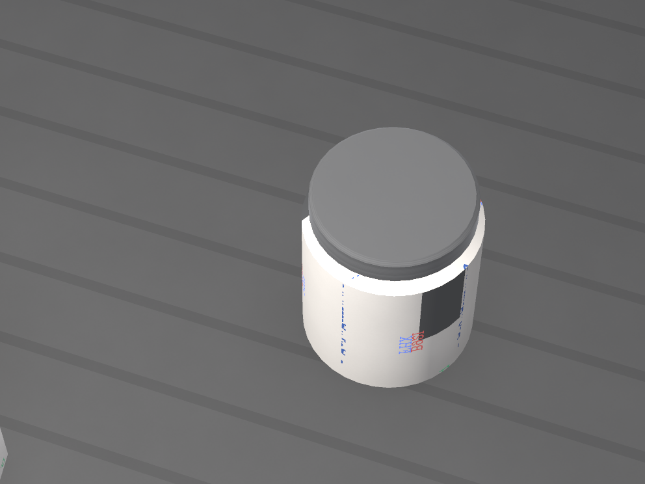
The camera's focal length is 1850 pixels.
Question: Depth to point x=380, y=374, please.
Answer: 34.5 inches

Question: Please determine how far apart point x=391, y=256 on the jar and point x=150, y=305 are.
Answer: 6.4 inches

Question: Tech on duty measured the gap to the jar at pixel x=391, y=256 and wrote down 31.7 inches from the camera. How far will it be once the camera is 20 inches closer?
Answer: 11.7 inches

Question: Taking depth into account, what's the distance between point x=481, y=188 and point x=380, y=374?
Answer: 5.3 inches

